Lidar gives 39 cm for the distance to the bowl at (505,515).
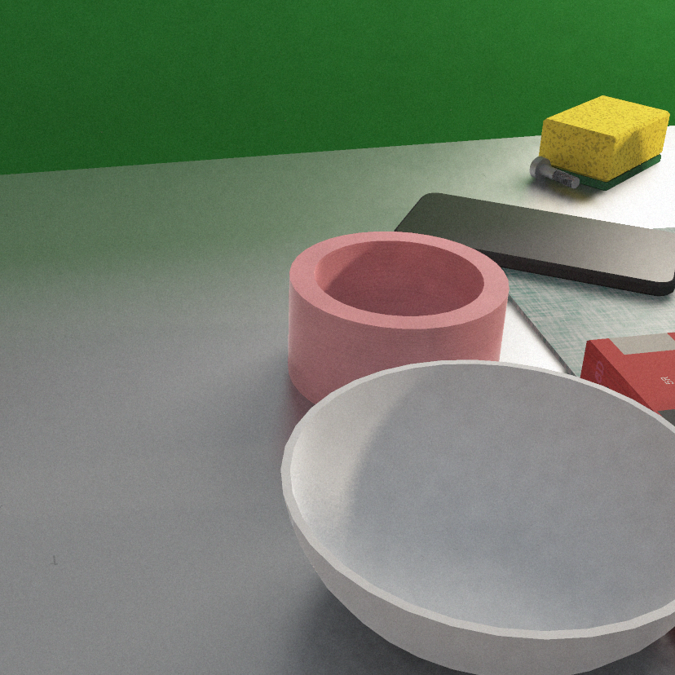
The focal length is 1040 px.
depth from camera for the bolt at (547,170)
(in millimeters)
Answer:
706 millimetres
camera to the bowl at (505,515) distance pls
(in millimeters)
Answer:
390 millimetres
